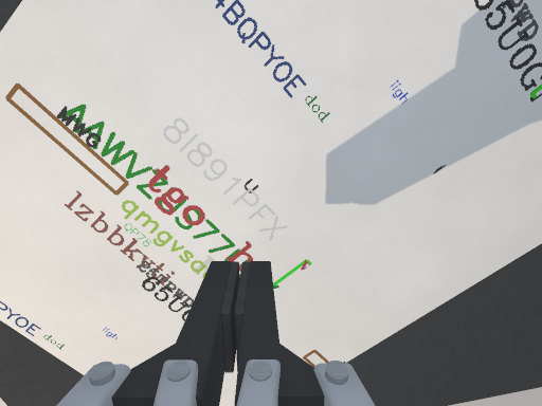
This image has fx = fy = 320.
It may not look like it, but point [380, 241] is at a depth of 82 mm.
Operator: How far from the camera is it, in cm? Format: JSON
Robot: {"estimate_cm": 8.2}
